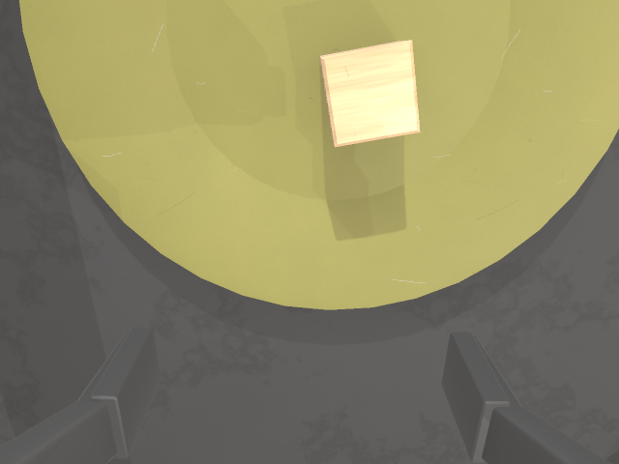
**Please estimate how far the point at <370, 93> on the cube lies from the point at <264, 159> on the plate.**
Approx. 5.6 centimeters.

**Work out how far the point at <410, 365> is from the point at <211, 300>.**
Approx. 10.3 centimeters.

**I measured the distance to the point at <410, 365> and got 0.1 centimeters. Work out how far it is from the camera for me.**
About 22.7 centimeters, going by the photo. Is 0.1 centimeters a typo?

